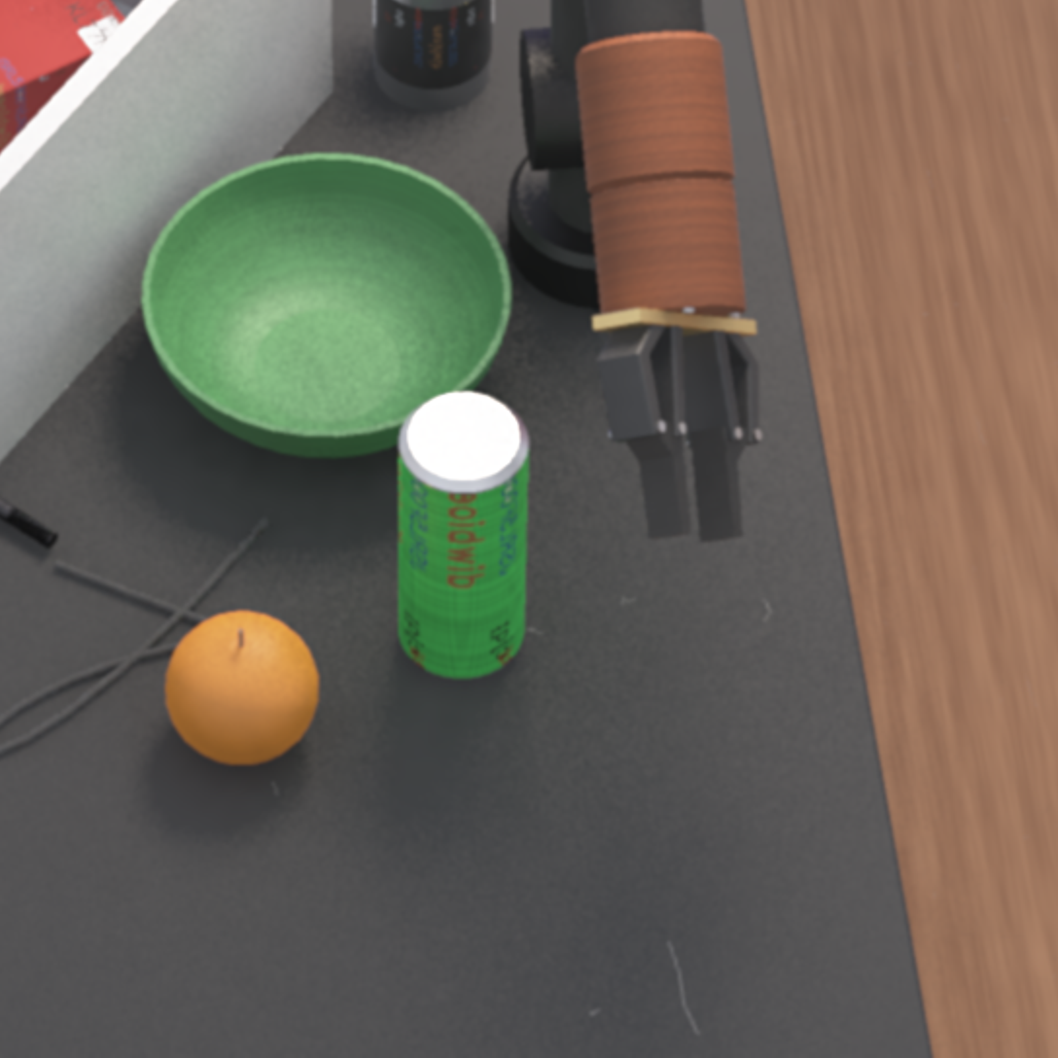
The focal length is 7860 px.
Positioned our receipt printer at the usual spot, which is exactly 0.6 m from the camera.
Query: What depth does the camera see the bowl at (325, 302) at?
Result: 3.44 m from the camera.
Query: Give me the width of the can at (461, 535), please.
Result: Probably around 0.05 m.
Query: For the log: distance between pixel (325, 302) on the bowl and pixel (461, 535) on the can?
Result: 0.24 m or so.
